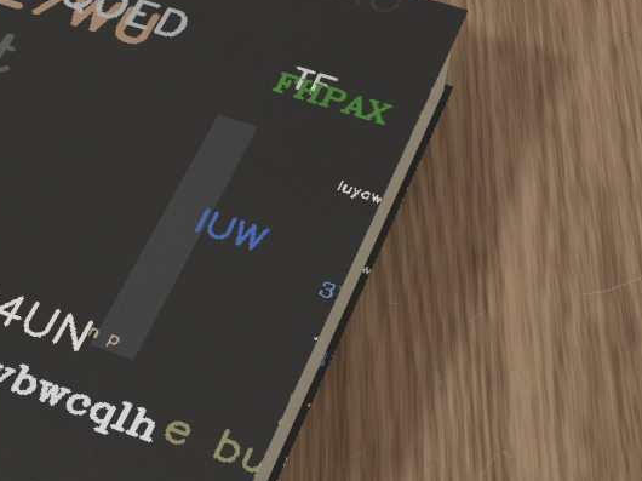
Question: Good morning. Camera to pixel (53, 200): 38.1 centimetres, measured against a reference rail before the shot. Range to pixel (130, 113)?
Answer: Depth: 40 centimetres.

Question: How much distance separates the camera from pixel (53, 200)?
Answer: That's given as 38.1 centimetres.

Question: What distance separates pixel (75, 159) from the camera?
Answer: It's 39 centimetres away.

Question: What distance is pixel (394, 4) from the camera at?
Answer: 42.9 centimetres from the camera.

